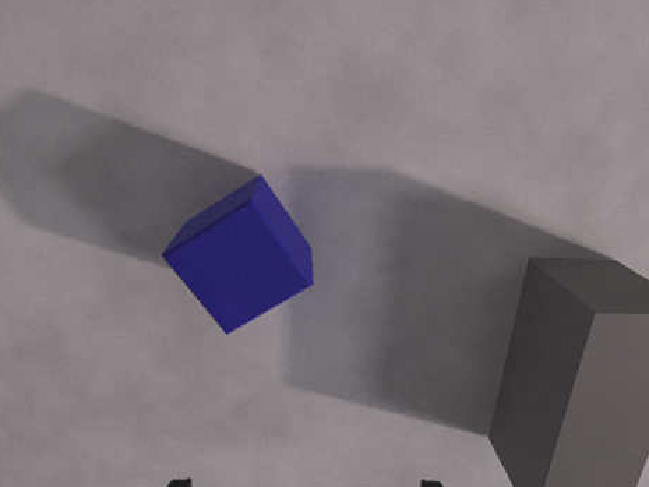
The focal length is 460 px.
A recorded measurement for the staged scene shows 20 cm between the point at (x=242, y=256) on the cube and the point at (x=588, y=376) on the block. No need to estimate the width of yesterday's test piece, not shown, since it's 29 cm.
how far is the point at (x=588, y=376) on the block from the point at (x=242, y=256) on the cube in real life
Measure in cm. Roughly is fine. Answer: The stated value is 20 cm.
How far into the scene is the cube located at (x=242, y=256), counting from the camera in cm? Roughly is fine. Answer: Depth: 24 cm.
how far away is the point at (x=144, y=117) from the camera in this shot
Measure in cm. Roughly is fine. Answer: The camera is 26 cm from the point at (x=144, y=117).
